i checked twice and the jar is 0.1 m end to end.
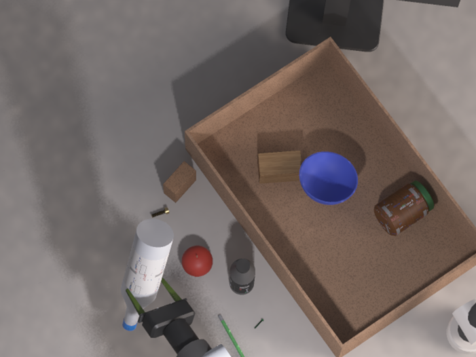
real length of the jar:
0.1 m
